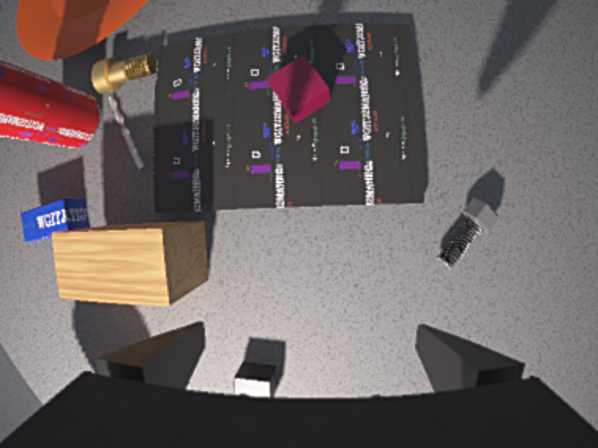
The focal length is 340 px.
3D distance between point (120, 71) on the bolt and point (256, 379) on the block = 27 centimeters
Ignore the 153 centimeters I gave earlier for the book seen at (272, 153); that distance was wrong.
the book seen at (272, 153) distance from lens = 25 centimeters
